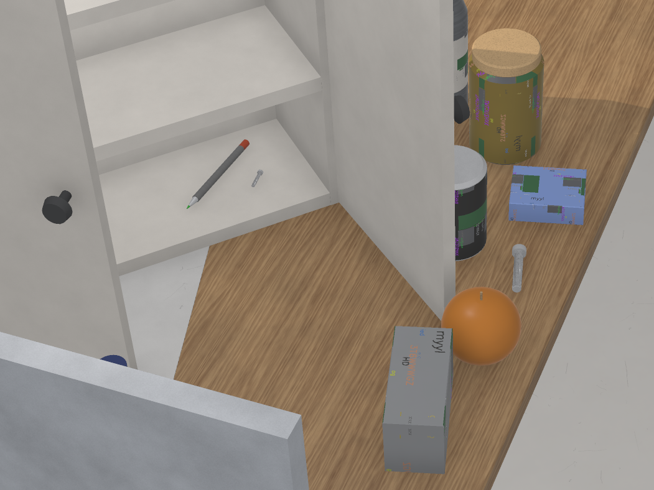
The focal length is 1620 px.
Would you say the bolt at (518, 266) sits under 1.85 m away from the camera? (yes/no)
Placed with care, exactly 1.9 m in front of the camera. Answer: no
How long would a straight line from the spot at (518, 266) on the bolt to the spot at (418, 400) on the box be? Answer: 0.3 m
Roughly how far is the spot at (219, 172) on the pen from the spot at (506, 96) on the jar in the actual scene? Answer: 0.37 m
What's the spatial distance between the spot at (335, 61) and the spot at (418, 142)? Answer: 0.19 m
